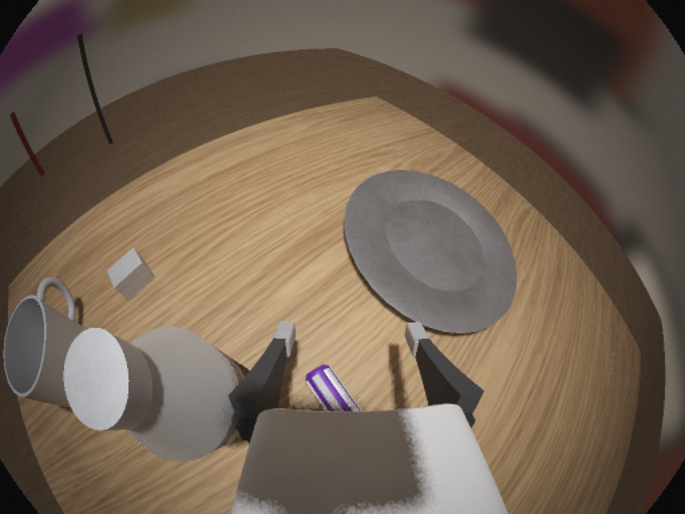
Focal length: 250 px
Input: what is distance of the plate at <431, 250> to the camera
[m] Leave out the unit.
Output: 0.29
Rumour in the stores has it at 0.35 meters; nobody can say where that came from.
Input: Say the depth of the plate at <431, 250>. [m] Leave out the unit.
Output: 0.29
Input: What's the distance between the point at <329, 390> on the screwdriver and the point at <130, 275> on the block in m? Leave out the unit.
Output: 0.22
